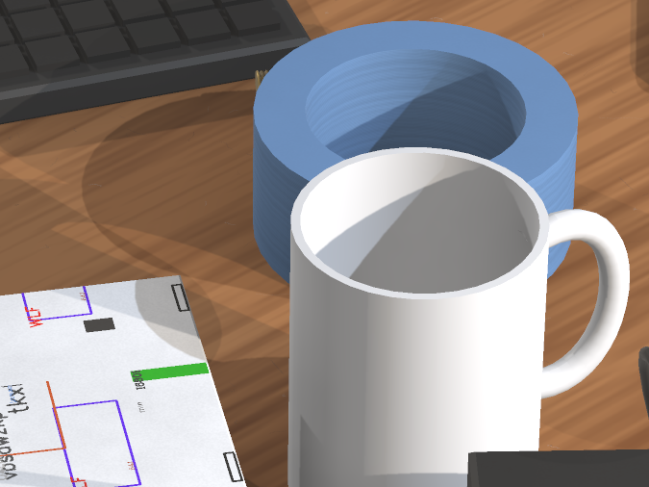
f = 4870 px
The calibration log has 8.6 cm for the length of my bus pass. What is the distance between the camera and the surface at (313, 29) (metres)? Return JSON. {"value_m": 1.8}
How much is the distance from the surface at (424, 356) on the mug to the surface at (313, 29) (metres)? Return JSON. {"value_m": 0.32}
